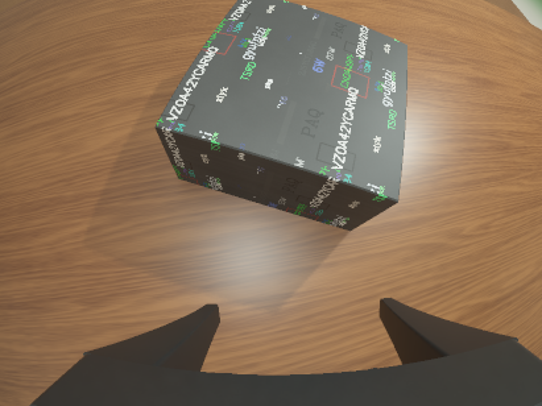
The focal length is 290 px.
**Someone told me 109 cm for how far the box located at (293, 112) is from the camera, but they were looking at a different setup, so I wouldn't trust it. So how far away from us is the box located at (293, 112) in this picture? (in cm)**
14.2

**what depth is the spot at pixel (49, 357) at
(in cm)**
14.7

